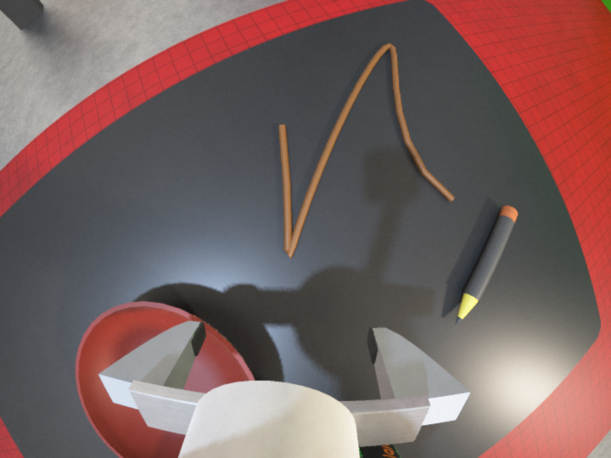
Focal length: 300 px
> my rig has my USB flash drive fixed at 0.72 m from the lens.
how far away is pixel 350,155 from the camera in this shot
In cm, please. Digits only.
21.9
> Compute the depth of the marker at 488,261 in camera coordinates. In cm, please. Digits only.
20
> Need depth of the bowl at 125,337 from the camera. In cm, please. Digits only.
18.3
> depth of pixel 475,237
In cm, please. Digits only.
21.6
